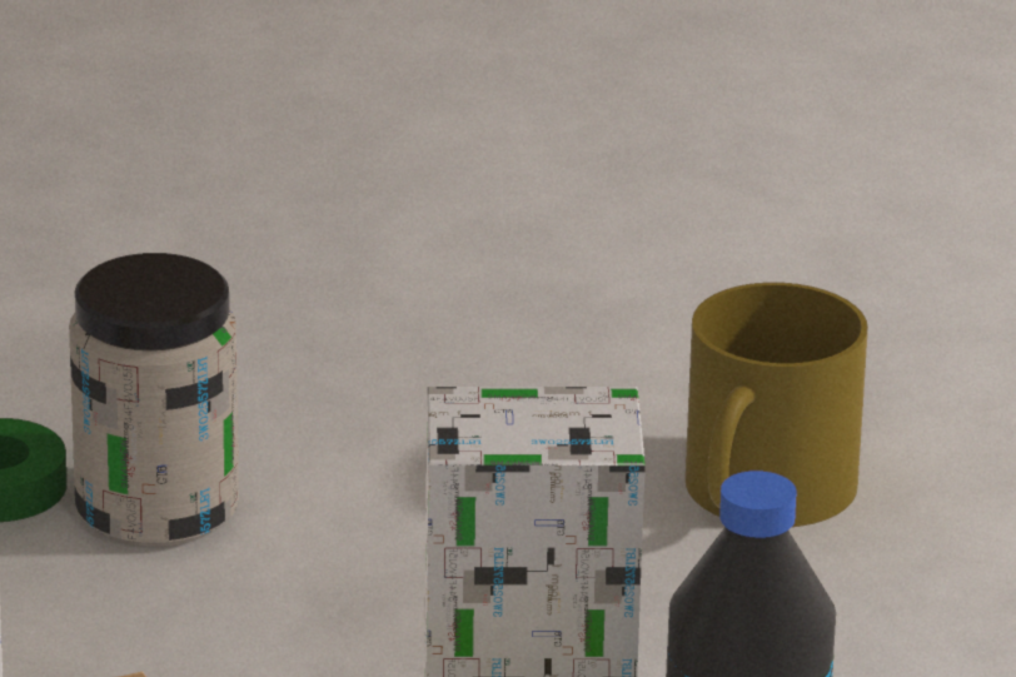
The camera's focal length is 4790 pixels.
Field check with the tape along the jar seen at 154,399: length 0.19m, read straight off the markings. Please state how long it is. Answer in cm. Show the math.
Actual span = 19.0 cm (as stated)
So the length is 19.0 cm.
